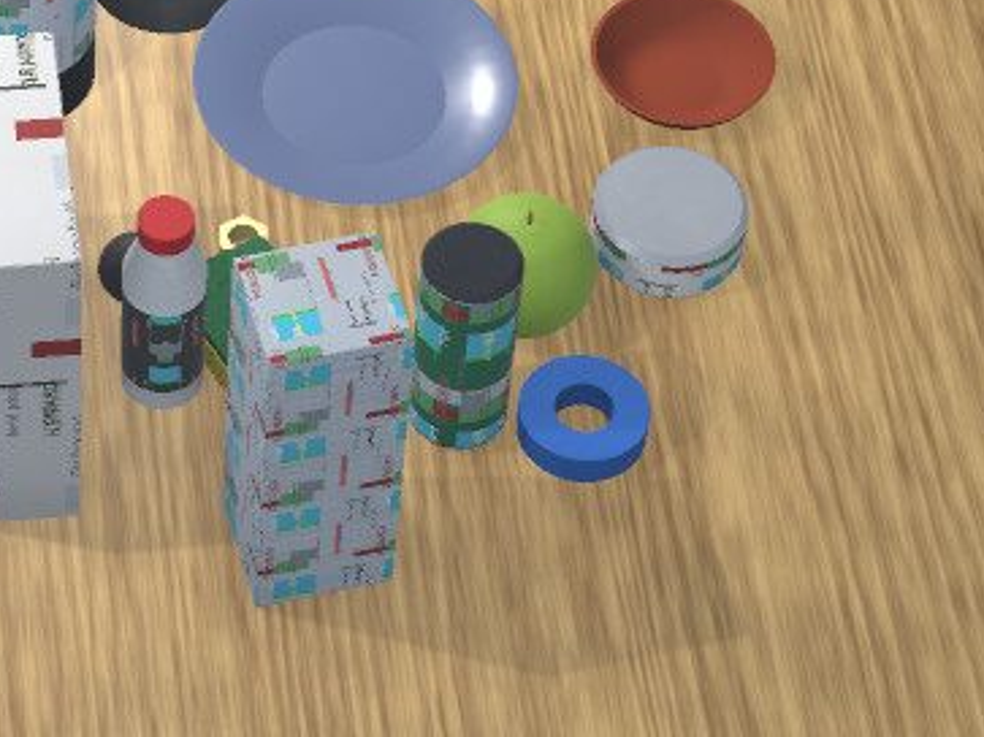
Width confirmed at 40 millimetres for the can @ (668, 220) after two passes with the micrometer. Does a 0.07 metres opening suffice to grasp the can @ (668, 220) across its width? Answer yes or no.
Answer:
yes
